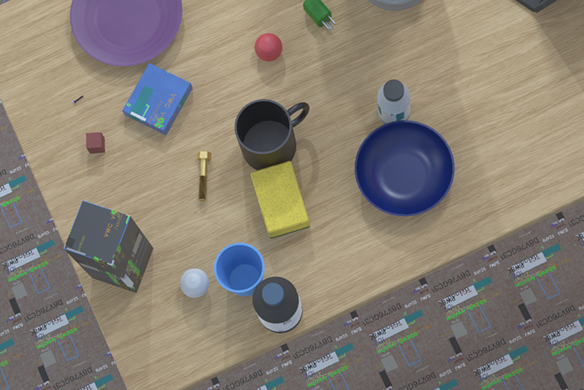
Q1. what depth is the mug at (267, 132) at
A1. 7 ft.

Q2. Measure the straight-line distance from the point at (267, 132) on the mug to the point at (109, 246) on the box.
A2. 1 ft.

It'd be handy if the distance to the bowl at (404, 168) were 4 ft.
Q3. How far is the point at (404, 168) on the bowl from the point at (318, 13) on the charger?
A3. 1 ft.

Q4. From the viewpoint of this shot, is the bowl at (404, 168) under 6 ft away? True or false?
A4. False.

